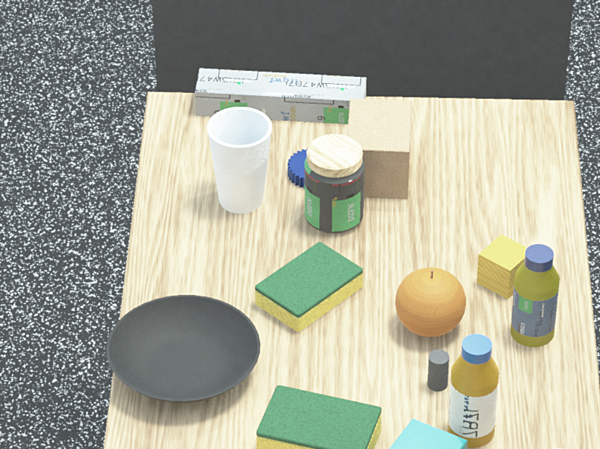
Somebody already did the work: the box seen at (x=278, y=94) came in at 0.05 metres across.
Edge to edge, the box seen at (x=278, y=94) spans 0.05 metres.
